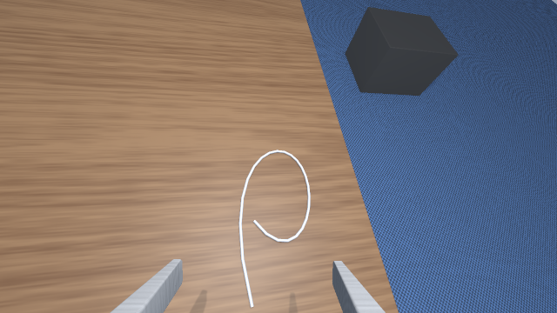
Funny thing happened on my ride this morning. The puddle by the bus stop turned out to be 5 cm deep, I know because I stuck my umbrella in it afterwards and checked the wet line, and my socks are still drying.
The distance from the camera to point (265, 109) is 43 cm.
